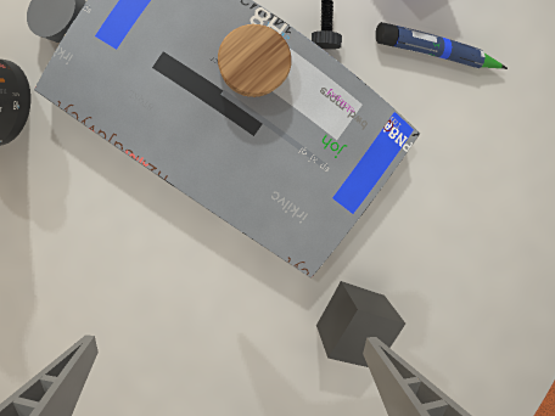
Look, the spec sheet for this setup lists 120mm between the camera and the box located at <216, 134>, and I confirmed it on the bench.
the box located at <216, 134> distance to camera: 120mm
